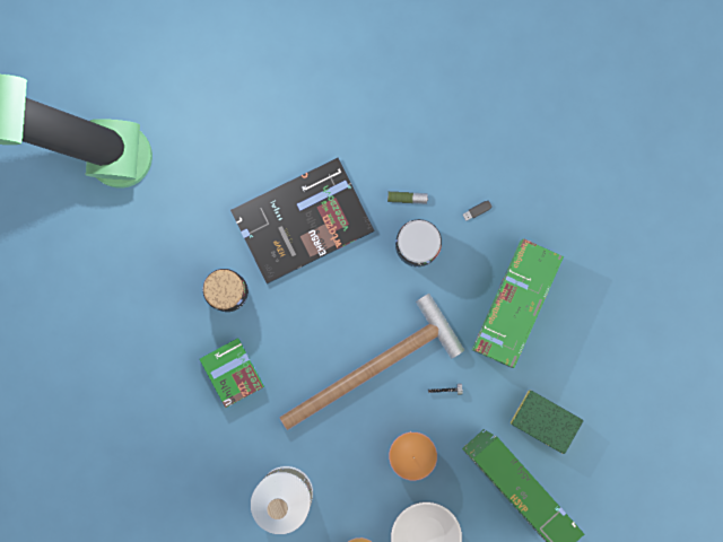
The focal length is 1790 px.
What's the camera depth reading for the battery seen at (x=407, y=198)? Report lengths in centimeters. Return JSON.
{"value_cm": 294}
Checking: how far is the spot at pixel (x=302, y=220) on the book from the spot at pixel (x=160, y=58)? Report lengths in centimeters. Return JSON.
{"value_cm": 36}
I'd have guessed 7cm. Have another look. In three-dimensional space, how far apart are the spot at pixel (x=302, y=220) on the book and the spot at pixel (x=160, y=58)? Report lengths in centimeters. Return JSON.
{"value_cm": 36}
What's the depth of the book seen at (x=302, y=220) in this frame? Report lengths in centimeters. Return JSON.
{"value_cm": 294}
